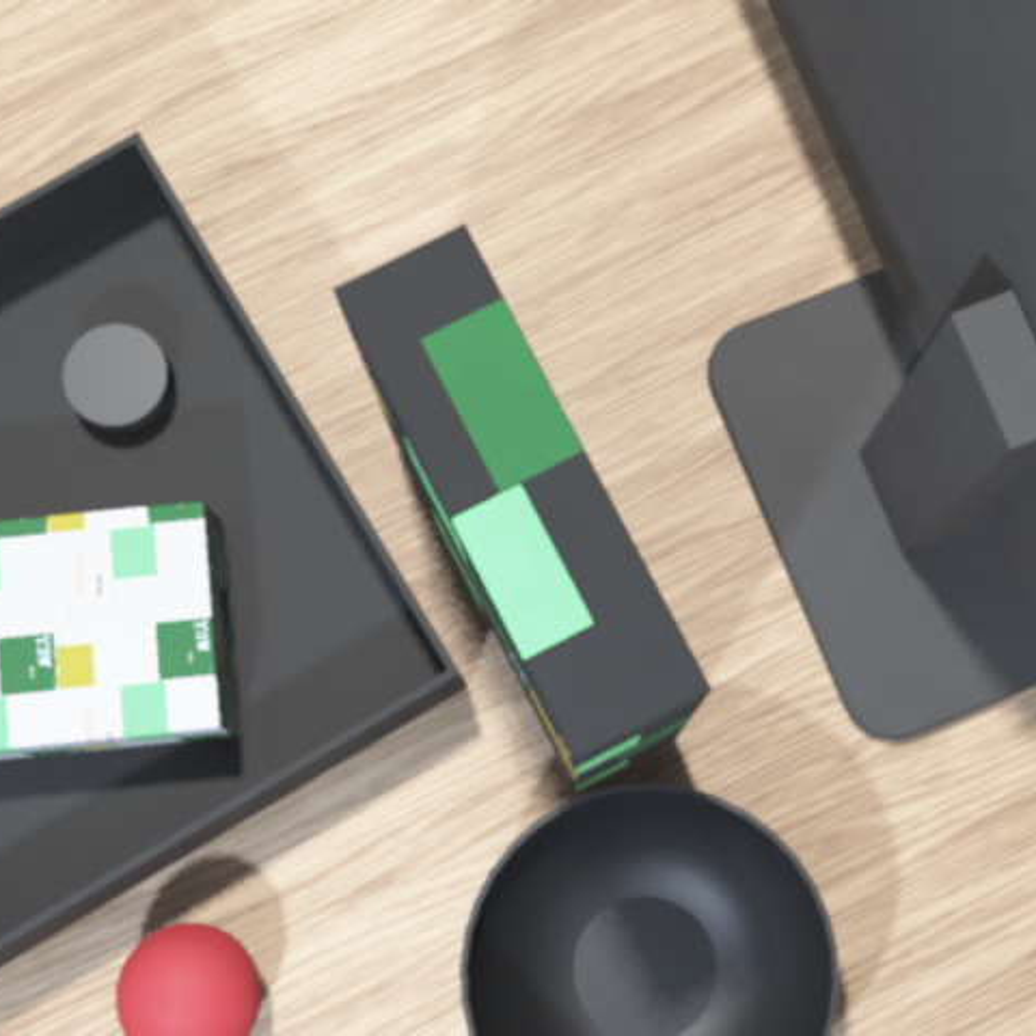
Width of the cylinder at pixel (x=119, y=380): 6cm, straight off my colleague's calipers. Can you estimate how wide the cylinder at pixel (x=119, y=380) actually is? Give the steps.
Physical size = 6.0 cm (from the question)
There's nothing to calculate: the width is 6.0 cm.
